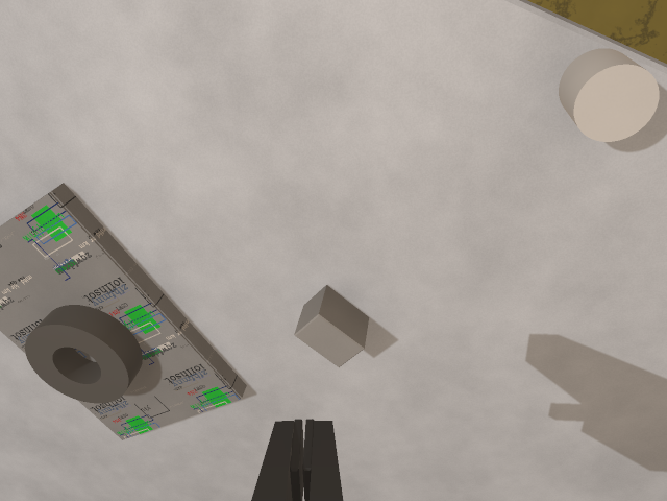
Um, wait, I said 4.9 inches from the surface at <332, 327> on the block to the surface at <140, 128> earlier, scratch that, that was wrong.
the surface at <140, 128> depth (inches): 10.4
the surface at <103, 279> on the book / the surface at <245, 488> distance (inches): 8.8
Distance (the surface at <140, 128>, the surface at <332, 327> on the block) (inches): 5.7
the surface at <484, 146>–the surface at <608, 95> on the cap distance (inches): 2.3
